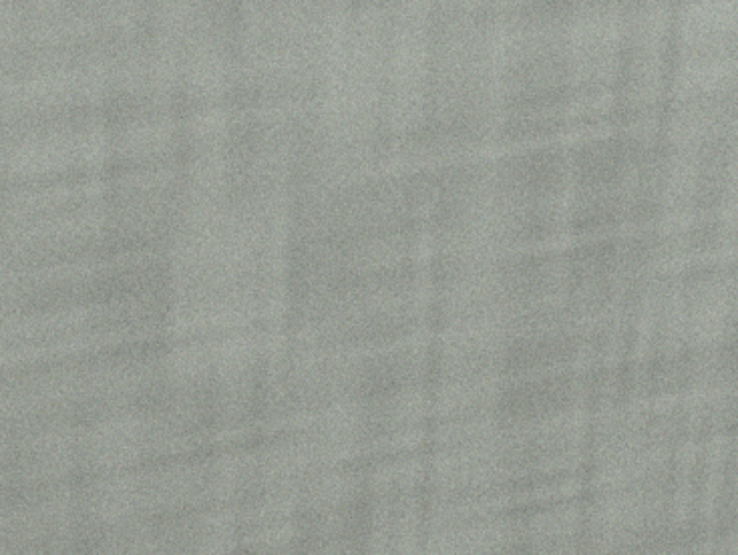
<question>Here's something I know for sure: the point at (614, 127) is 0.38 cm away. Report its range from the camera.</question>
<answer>That 0.38 cm doesn't fit this picture. I'd estimate 0.38 metres.</answer>
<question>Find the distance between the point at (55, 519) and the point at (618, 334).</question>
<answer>0.068 metres.</answer>
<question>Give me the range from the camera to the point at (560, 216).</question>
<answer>0.384 metres.</answer>
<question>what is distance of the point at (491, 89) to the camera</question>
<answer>0.371 metres.</answer>
